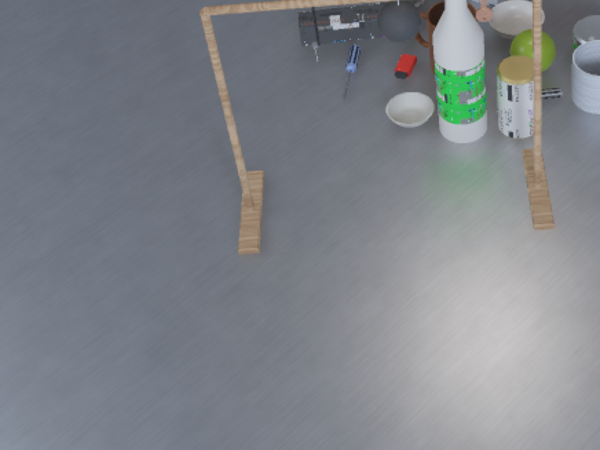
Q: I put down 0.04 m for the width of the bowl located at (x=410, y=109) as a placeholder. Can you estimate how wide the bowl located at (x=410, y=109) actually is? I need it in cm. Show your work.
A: Depth ≈ 199.8 cm
Edges: (387, 110), (432, 110)
Span in pixels = 432 - 387 = 45 px
Focal length ≈ 1250 px
True span = depth * span in pixels / focal length = 199.8 * 45 / 1250 = 7.2 cm
